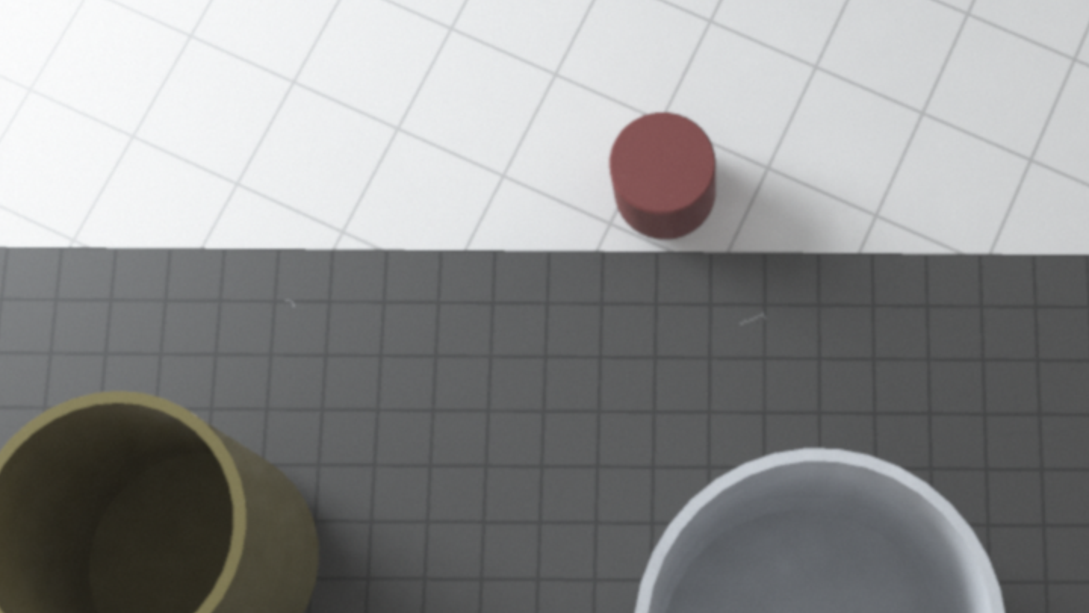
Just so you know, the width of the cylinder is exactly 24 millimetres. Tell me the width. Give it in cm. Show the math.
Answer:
Actual span = 2.4 cm (your figure)
Answer: 2.4 cm
